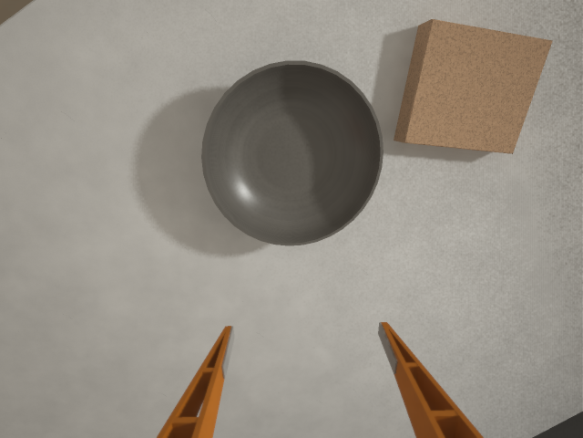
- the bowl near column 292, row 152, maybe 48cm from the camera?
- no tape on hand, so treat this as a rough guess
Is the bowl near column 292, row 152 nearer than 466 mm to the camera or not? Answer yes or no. Yes.
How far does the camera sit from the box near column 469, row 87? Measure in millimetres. About 295 mm.
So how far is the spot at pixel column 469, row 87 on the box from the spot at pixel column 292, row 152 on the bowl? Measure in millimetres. About 186 mm.
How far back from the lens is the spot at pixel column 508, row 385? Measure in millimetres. About 507 mm.
